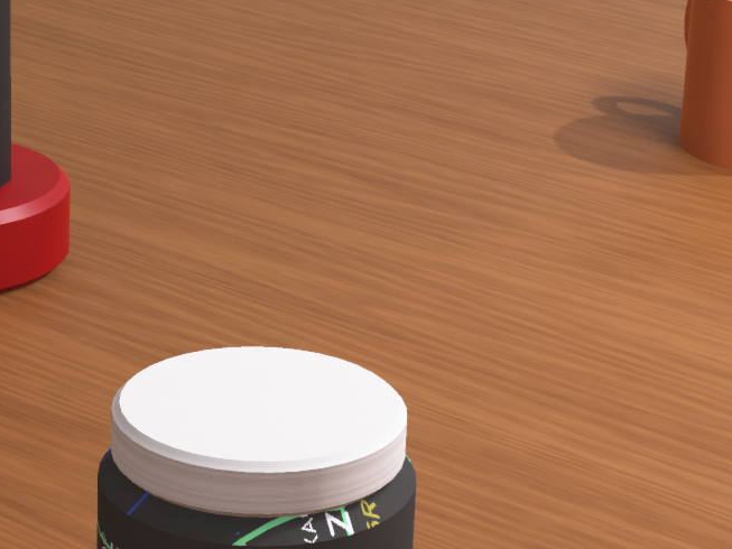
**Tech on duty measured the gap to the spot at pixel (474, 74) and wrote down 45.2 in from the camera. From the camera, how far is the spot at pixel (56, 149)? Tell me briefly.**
40.4 in.

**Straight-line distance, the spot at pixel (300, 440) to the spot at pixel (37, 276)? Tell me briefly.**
Straight line: 14.1 in.

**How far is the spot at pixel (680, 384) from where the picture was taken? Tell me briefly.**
Depth: 32.7 in.

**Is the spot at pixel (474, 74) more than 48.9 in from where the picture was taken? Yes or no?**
no

